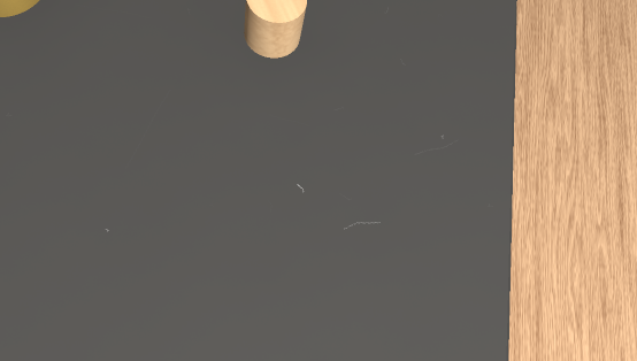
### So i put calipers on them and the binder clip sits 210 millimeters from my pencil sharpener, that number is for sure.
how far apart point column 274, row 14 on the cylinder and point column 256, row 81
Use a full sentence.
The 3D distance between point column 274, row 14 on the cylinder and point column 256, row 81 comes to 37 millimeters.

